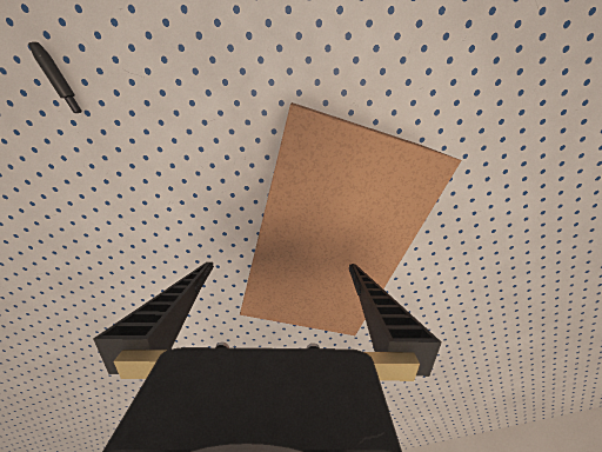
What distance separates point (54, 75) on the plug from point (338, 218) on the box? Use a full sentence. Measured point to point, point (54, 75) on the plug and point (338, 218) on the box are 8.6 inches apart.
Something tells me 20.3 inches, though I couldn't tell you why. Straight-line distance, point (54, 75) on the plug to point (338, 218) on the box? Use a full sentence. Measured point to point, point (54, 75) on the plug and point (338, 218) on the box are 8.6 inches apart.
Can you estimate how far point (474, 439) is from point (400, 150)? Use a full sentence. The distance from point (400, 150) to point (474, 439) is 24 inches.
